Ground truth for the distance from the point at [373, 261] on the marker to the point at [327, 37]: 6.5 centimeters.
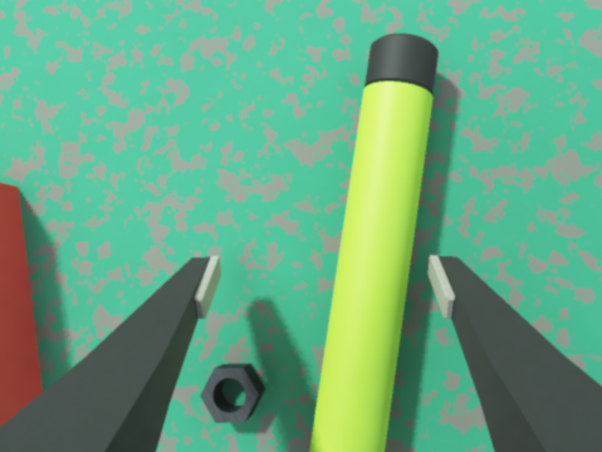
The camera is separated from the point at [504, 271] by 12.1 centimeters.
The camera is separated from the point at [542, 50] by 12.4 centimeters.
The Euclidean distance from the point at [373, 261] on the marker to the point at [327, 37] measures 6.5 centimeters.
